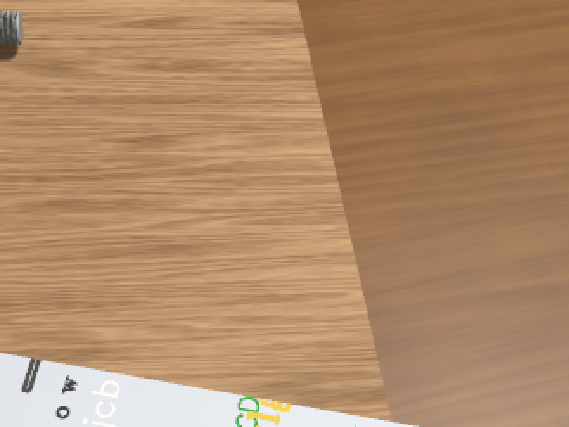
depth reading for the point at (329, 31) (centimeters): 40.6
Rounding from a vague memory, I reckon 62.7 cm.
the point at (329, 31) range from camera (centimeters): 40.6
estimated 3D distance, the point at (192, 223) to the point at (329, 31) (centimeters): 14
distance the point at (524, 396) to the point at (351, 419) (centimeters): 7.8
